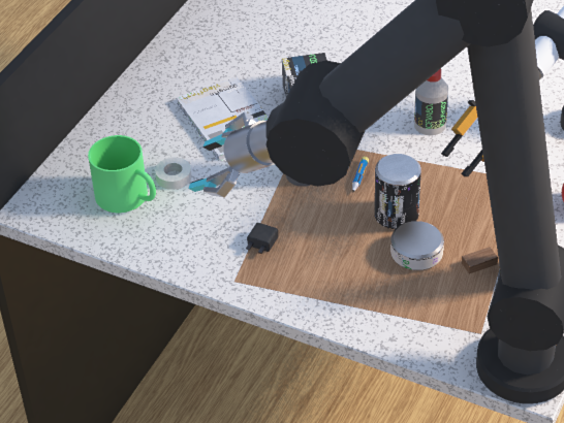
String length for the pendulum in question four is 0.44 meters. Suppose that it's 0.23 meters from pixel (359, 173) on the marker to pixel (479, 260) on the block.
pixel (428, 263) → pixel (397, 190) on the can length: 0.1 meters
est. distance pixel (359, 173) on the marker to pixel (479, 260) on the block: 0.23 meters
